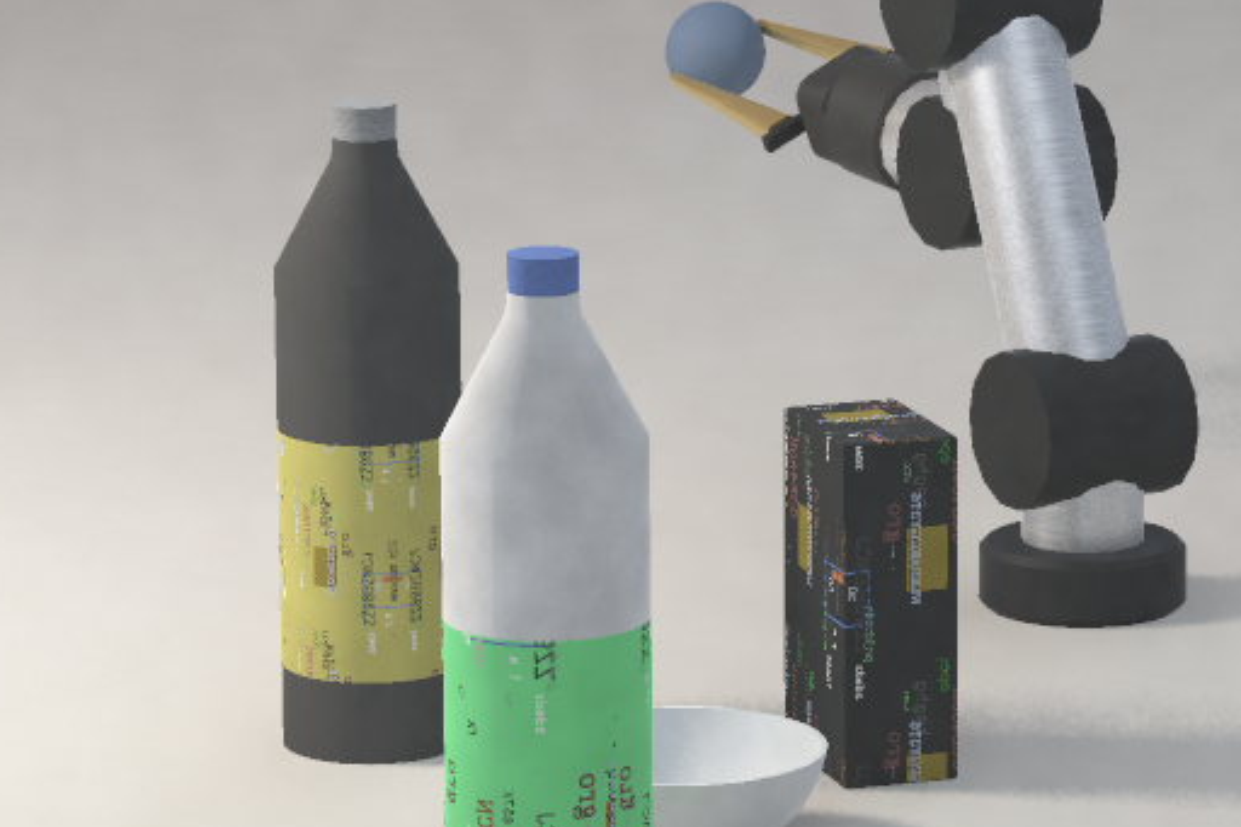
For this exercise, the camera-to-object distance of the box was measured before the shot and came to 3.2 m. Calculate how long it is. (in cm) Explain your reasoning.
Distance from the camera ≈ 320.0 cm (from the question)
Edge pixels: (870, 401), (870, 786)
Apparent size = 786 - 401 = 385 px
Focal length ≈ 6570 px
Physical size = distance from the camera × apparent size / focal length = 320.0 × 385 / 6570 = 18.8 cm
